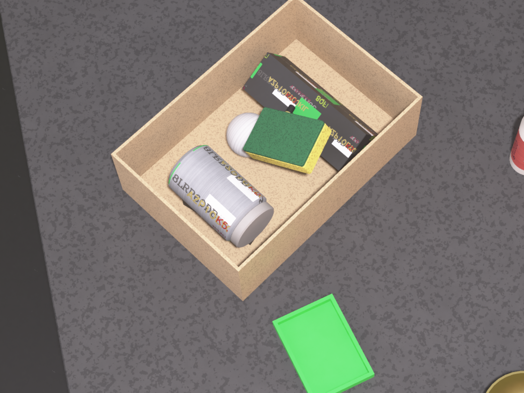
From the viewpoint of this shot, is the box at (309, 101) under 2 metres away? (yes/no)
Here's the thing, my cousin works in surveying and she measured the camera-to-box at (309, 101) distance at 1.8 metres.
Yes.
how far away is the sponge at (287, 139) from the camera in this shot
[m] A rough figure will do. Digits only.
1.7
